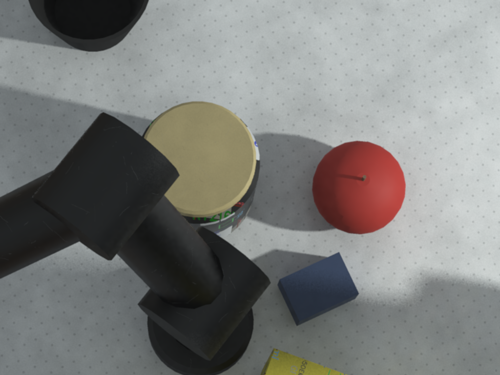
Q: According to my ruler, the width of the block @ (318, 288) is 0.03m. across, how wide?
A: 0.03m
